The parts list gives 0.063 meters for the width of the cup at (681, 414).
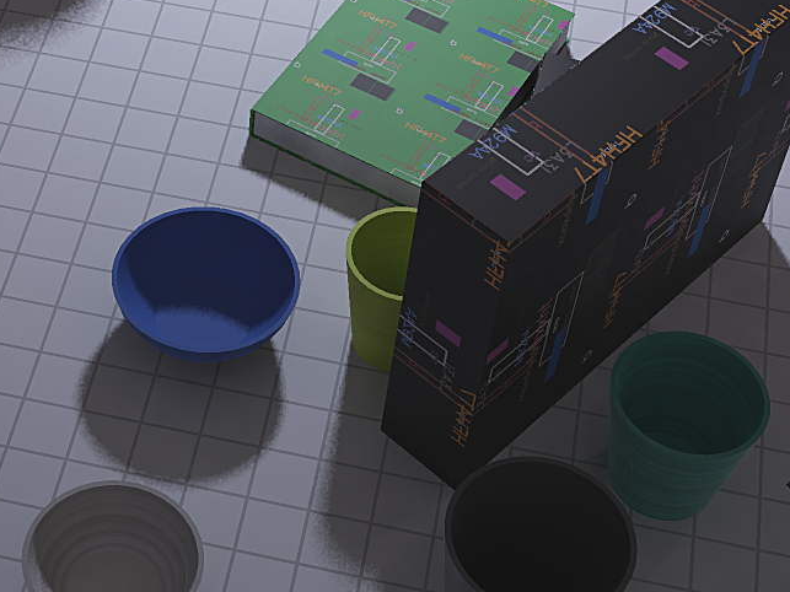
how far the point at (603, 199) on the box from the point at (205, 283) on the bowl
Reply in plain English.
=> 0.212 meters
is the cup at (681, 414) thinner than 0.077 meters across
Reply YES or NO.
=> YES.
